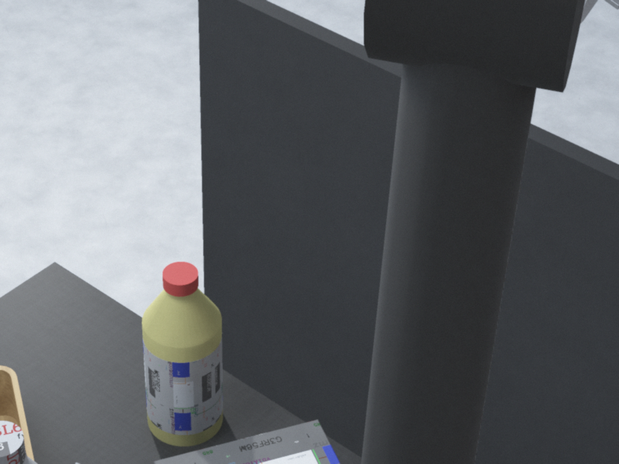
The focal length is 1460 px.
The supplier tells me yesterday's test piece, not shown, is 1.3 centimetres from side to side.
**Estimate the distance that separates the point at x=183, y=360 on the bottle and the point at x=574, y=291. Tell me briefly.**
approx 37.8 centimetres

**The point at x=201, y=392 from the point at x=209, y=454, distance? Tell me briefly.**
roughly 9 centimetres

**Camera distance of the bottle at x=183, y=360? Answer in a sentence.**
It's roughly 123.7 centimetres from the lens.

